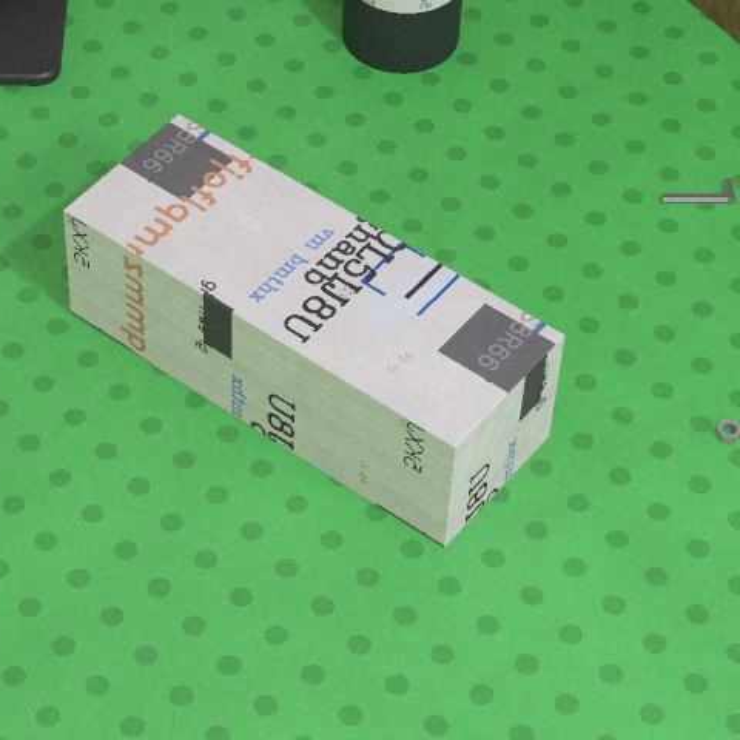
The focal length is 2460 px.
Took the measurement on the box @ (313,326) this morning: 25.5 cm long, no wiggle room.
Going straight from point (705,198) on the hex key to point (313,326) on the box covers 27.9 cm.
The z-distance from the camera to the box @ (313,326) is 116.9 cm.
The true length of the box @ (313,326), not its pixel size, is 25.5 cm.
